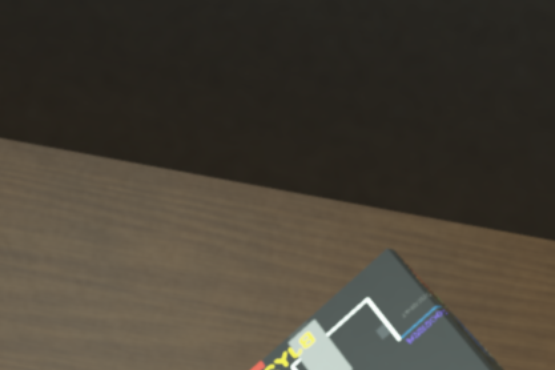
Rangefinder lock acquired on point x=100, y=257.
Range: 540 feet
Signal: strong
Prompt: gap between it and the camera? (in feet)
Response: 540 feet can't be right. It looks like about 5.8 feet.

